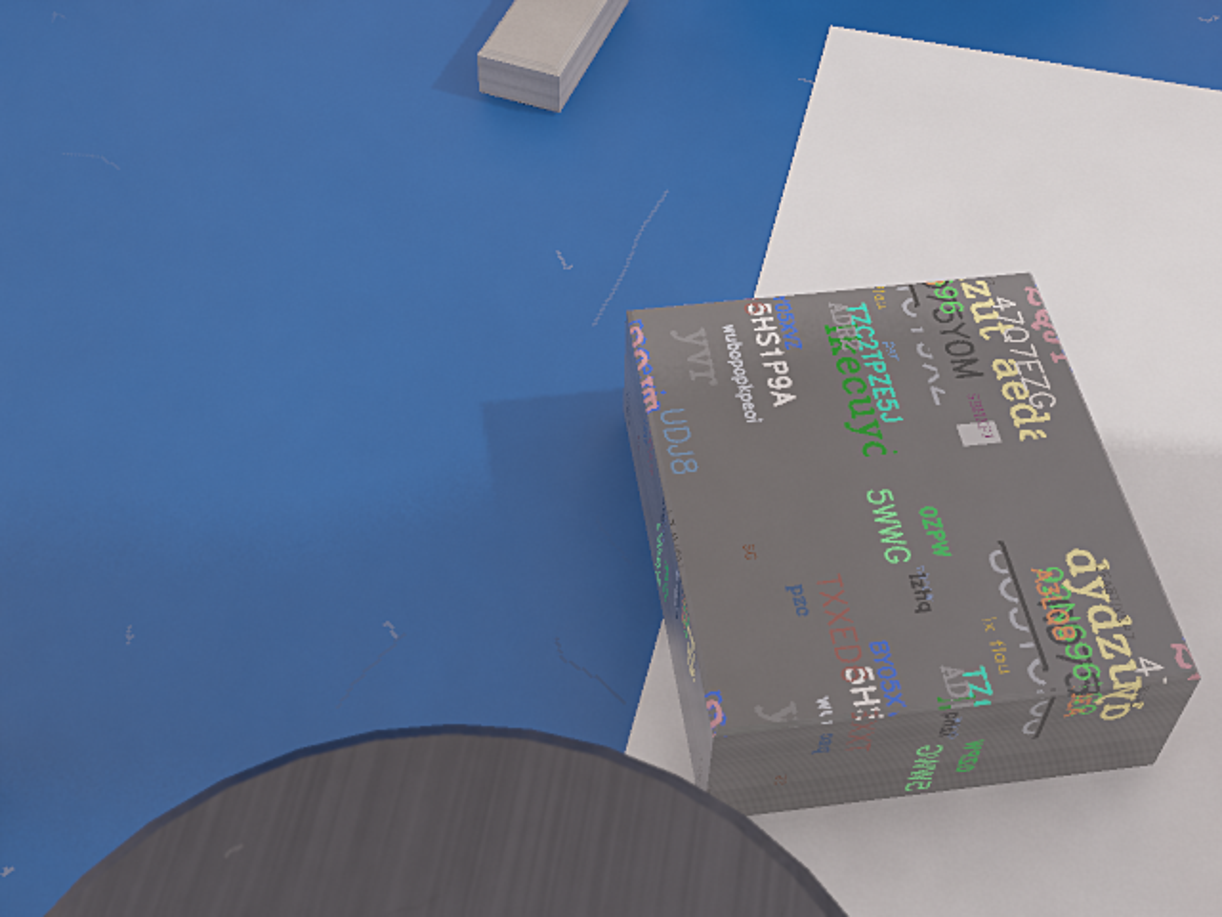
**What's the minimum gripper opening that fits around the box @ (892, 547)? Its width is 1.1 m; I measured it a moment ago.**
1.1 m can't be right. It looks like about 0.075 m.

